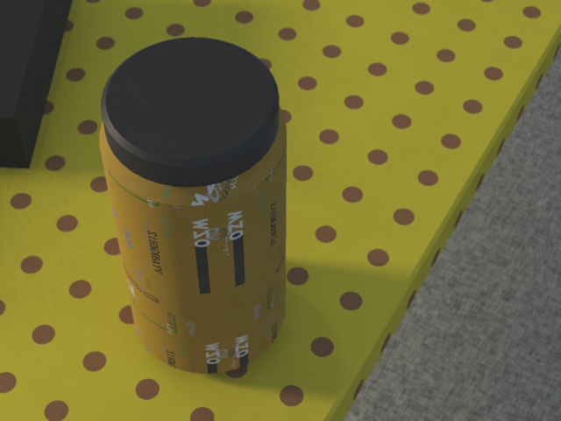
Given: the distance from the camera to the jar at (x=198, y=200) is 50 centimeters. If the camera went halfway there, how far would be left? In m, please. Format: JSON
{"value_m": 0.25}
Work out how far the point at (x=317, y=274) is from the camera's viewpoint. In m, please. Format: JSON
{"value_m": 0.673}
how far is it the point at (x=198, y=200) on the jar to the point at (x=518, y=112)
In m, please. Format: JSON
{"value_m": 0.356}
